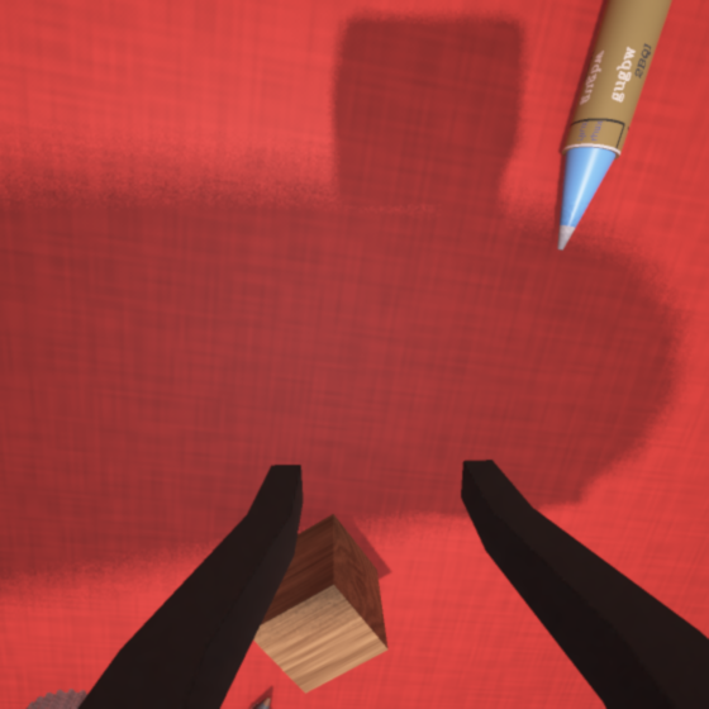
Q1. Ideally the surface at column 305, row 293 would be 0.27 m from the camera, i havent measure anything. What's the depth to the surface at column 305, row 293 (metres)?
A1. 0.125

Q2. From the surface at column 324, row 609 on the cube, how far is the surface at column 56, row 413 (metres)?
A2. 0.108

